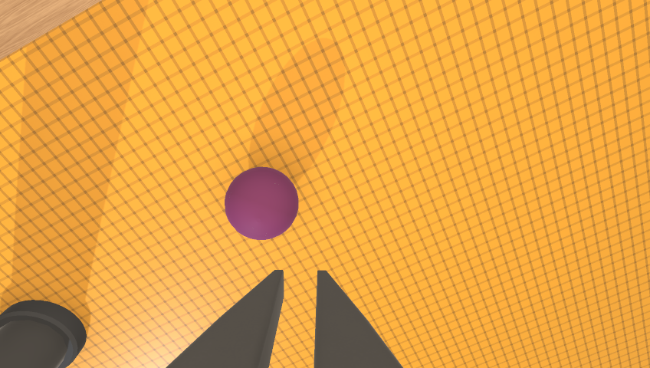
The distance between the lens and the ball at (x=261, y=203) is 277 mm.
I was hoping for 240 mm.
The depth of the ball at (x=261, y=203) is 277 mm.
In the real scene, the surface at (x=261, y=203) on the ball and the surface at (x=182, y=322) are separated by 220 mm, point to point.
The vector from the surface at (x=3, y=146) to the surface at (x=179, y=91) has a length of 170 mm.
